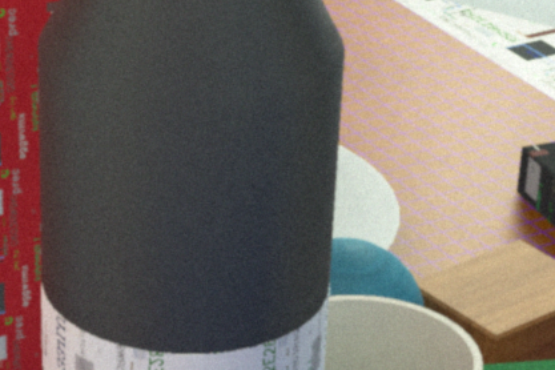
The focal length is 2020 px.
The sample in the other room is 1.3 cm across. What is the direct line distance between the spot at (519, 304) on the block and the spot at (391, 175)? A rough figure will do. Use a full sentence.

Measured point to point, the spot at (519, 304) on the block and the spot at (391, 175) are 18 cm apart.

